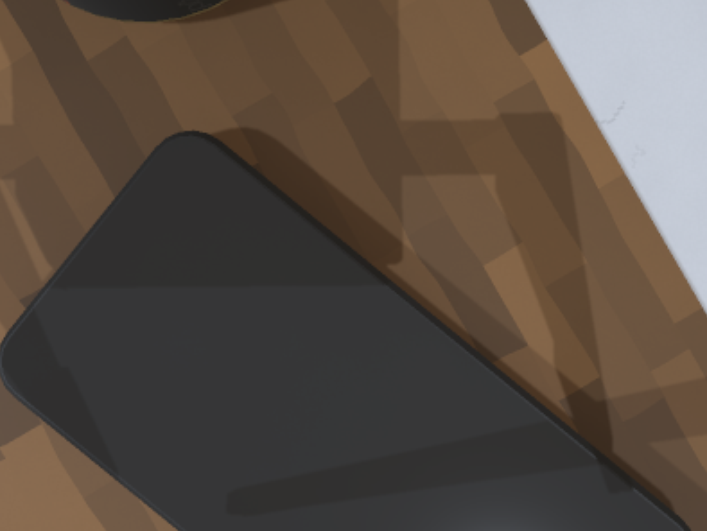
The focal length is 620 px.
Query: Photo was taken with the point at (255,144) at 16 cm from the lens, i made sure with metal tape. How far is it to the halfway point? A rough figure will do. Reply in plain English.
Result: That would be 8 cm.
